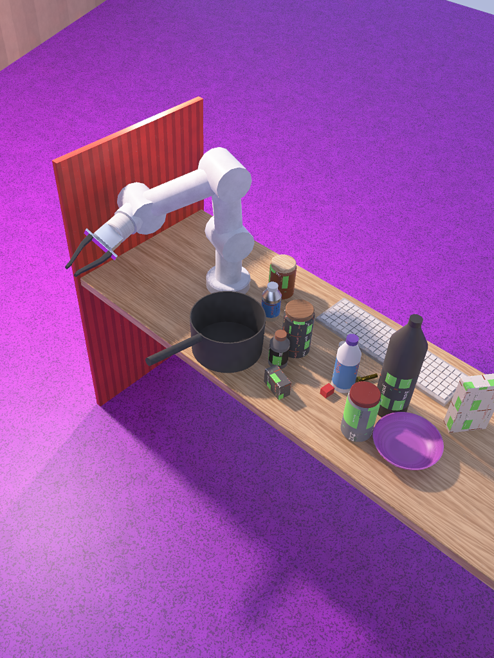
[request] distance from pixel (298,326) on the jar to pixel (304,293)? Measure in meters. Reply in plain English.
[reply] My estimate is 0.3 m.
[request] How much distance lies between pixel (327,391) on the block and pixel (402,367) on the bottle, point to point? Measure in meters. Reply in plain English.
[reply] I get 0.24 m.
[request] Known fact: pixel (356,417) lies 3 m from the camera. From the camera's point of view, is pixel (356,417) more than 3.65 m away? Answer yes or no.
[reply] No.
